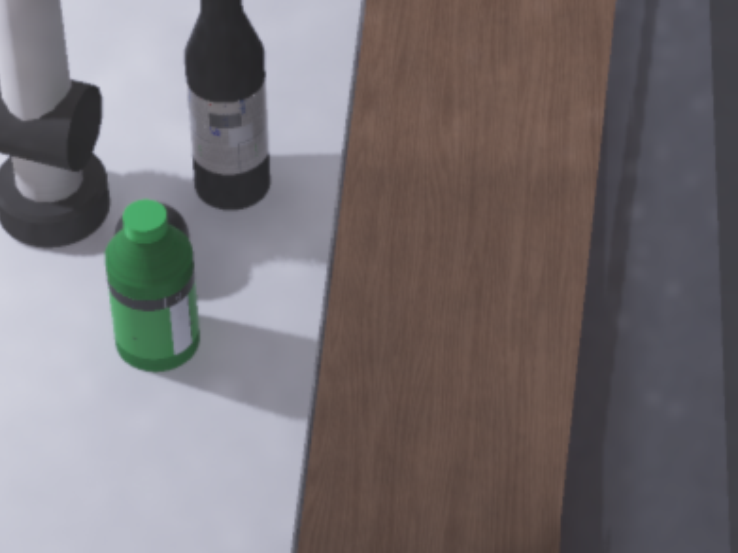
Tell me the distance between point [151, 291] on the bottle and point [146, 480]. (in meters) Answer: 0.13 meters
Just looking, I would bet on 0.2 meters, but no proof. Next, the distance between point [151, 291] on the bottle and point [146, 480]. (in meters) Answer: 0.13 meters
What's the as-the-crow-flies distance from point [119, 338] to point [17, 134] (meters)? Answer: 0.17 meters
